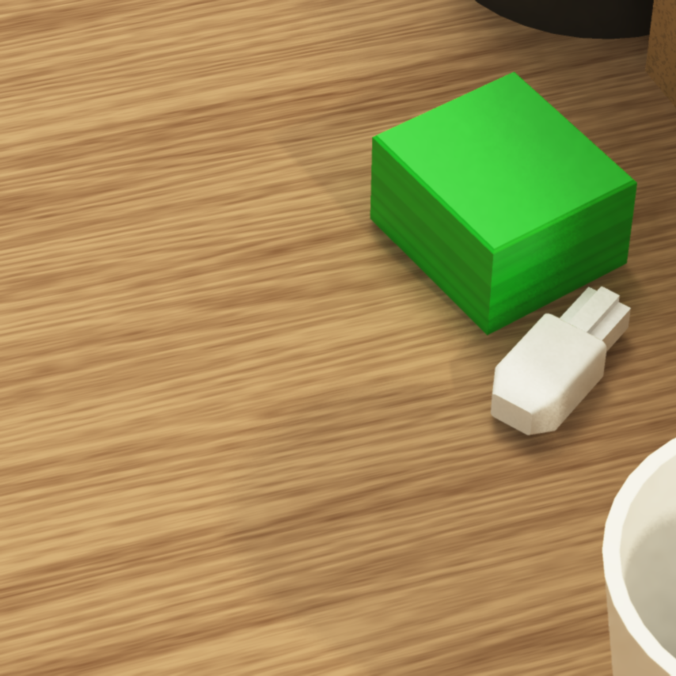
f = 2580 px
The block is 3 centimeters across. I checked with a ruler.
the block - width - 3 centimeters
